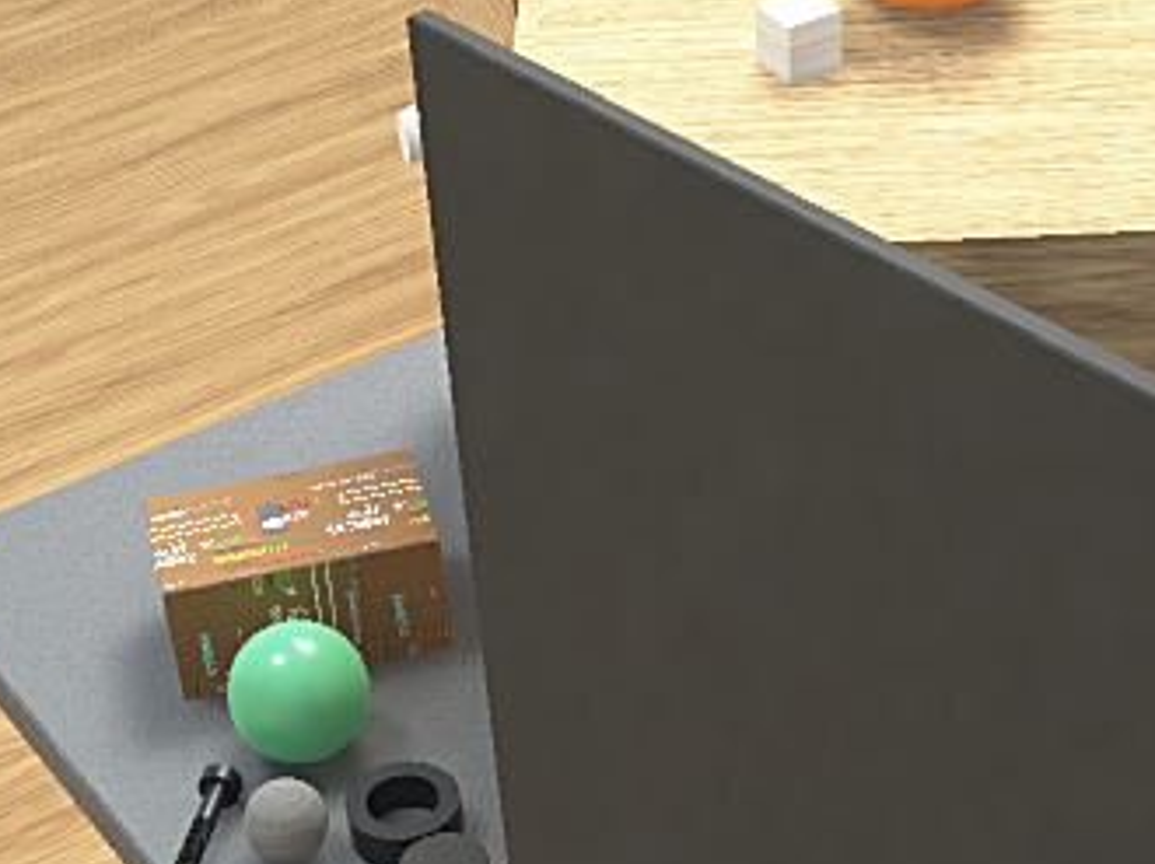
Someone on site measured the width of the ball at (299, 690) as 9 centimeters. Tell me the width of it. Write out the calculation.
Physical span ≈ 9.0 cm (your figure)
No estimate is needed, so the answer is 9.0 cm.
